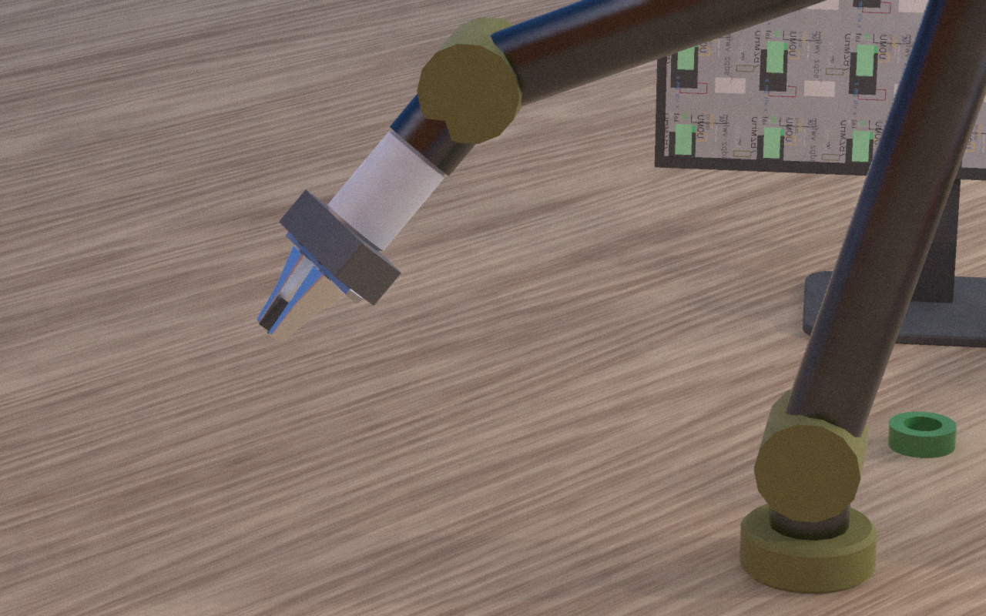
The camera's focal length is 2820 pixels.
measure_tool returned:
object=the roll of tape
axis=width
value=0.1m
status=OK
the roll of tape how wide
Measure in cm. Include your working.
Physical size = 10.0 cm (from the question)
No estimate is needed, so the answer is 10.0 cm.
